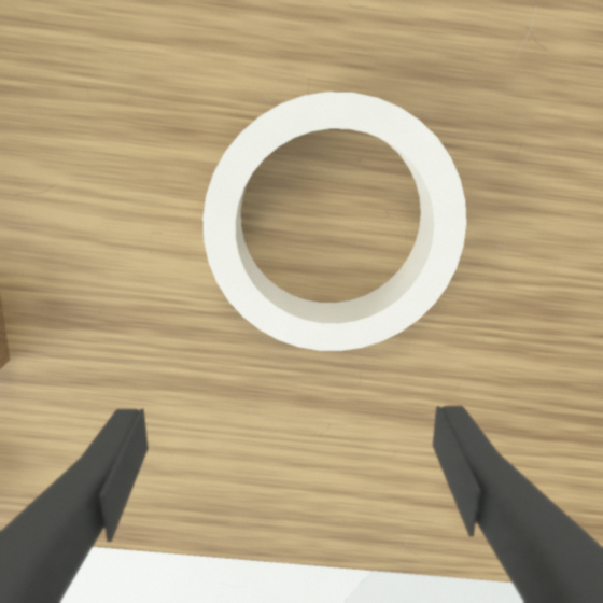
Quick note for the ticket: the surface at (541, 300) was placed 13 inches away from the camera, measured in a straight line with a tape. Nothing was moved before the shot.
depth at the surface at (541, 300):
13 inches
